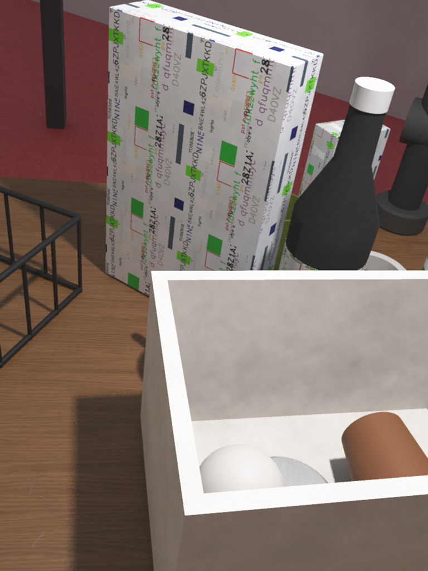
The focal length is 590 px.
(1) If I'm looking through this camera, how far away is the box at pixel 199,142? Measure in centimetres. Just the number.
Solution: 54
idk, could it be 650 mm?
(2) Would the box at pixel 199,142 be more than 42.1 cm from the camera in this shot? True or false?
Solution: True
